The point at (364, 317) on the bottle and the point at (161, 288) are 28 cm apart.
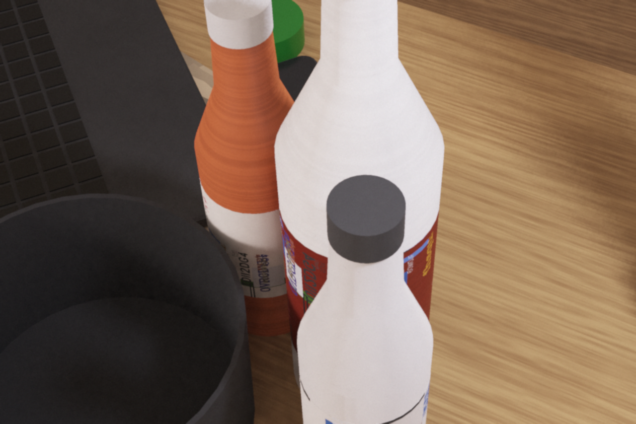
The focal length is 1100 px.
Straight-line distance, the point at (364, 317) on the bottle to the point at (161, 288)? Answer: I'll go with the given 28 cm.
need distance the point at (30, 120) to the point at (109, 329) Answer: Straight line: 21.3 cm.
